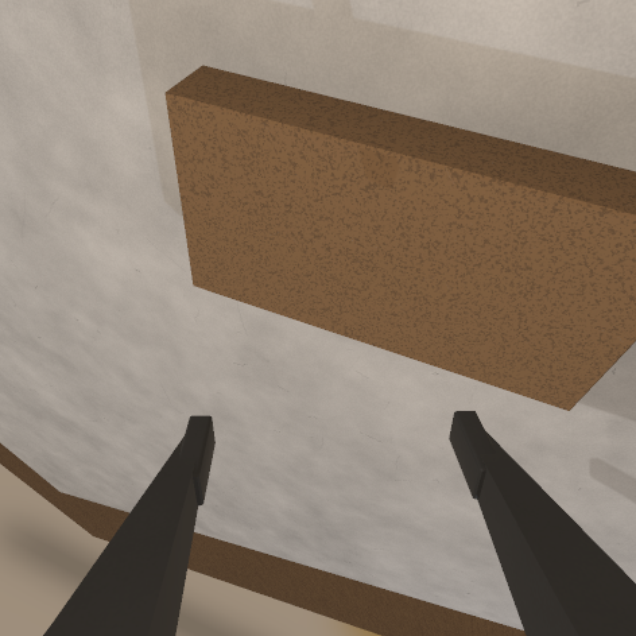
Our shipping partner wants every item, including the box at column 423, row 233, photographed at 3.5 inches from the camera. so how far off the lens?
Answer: 5.9 inches
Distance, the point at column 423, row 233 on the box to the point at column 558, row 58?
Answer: 2.2 inches
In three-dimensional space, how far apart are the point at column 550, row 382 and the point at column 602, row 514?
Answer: 5.6 inches
